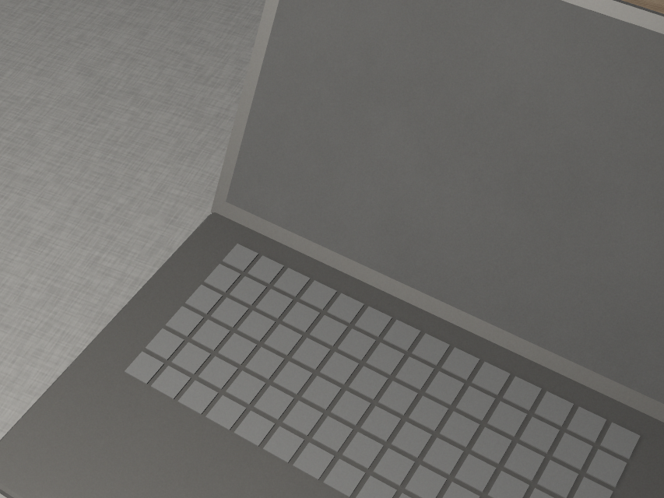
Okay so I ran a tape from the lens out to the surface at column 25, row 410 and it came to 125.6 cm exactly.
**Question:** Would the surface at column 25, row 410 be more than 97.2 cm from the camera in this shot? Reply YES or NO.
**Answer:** YES

